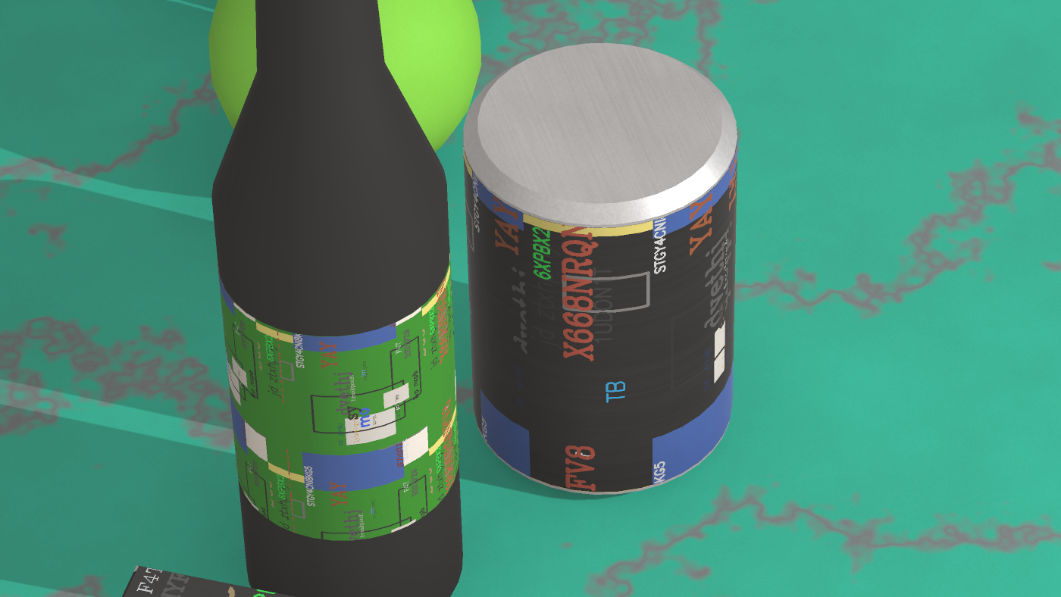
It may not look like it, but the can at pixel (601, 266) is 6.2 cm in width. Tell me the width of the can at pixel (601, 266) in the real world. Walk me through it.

True size = 6.2 cm (your figure)
There's nothing to calculate: the width is 6.2 cm.
